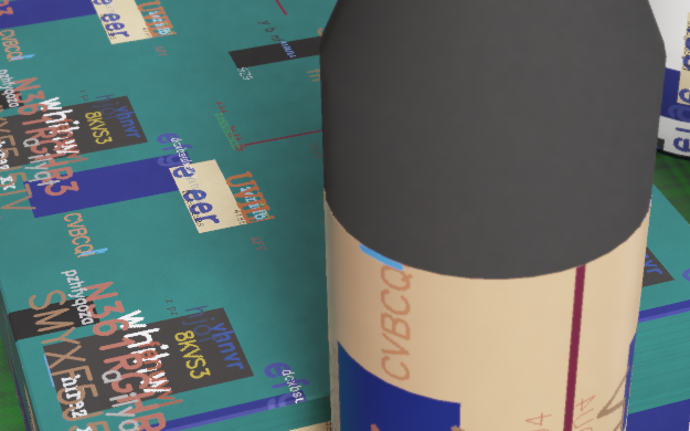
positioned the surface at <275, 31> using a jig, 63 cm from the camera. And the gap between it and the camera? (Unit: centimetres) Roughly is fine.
63 cm
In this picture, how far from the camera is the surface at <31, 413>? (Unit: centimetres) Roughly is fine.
47 cm
